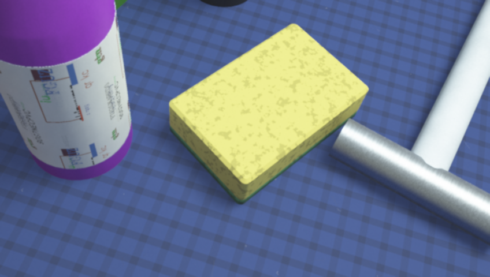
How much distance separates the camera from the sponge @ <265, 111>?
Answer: 31.4 cm
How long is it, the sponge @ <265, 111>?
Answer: 10.8 cm
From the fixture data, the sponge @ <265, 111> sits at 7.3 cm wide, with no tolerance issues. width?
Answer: 7.3 cm
